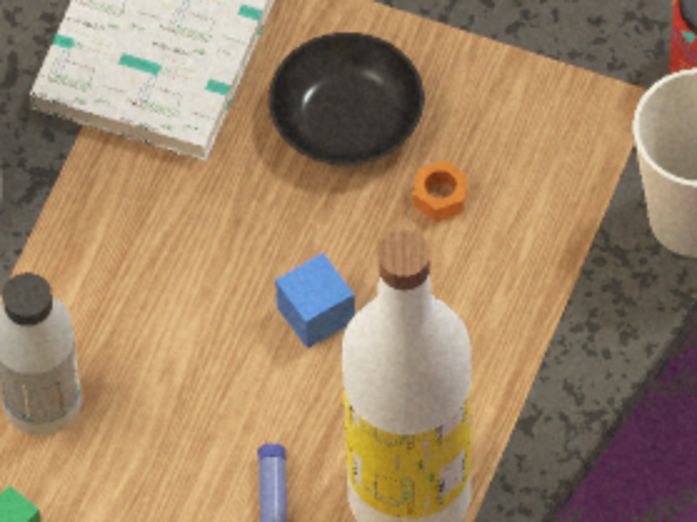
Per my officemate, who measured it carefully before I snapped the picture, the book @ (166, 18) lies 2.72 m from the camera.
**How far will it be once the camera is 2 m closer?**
0.72 m

